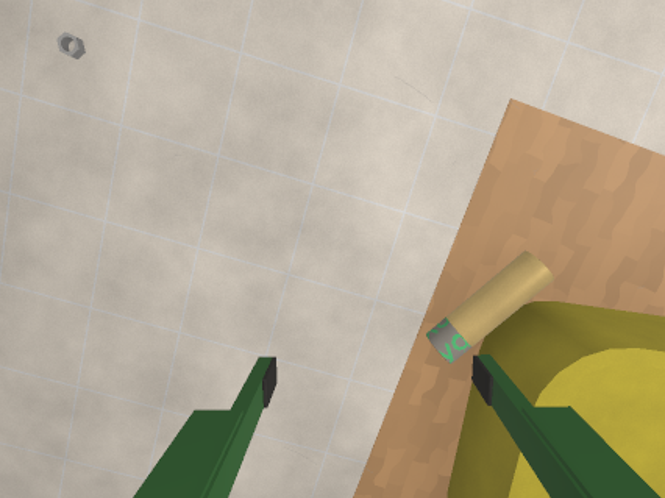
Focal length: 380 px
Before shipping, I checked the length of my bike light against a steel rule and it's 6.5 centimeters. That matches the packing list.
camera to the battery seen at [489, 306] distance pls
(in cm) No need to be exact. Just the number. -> 19
